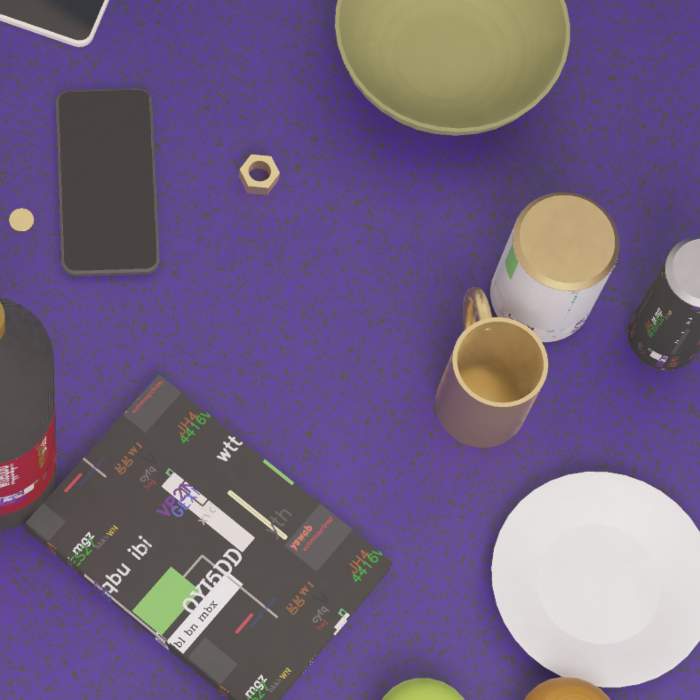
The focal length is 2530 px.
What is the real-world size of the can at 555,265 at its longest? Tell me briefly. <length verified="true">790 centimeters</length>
I think there's been a mix-up: it looks like 10 centimeters, not 790 centimeters.
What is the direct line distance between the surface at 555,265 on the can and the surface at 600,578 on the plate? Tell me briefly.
Looks like 22 centimeters.
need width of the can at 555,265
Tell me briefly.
My estimate is 7 centimeters.
